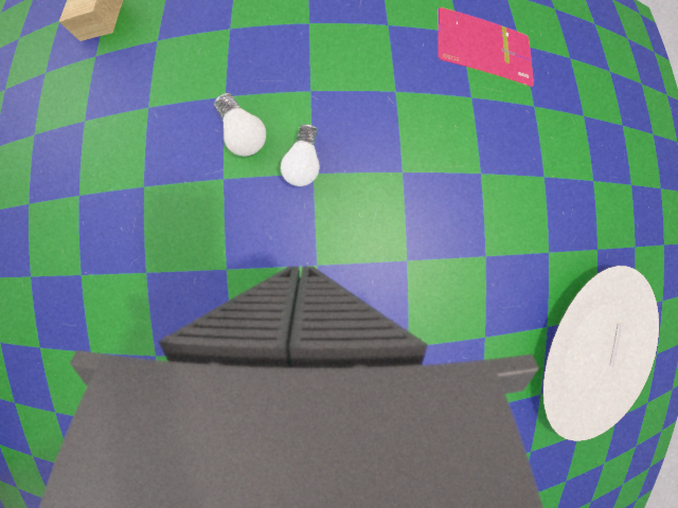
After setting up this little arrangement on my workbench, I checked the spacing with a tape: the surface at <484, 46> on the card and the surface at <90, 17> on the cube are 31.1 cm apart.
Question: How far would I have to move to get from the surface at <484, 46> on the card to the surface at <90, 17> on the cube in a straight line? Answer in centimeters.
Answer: 31.1 cm

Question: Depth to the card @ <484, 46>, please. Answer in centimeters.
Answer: Approximately 22.6 cm

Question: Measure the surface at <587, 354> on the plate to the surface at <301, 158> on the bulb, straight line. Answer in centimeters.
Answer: Approximately 27.8 cm

